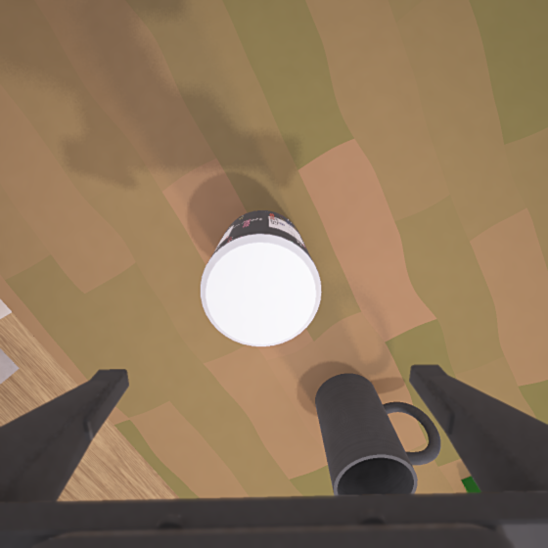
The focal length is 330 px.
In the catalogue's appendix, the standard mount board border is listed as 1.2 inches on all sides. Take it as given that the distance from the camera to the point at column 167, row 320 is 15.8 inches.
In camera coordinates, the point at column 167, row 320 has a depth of 15.8 inches.
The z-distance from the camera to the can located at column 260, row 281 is 9.5 inches.
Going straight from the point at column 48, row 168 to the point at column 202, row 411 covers 13.6 inches.
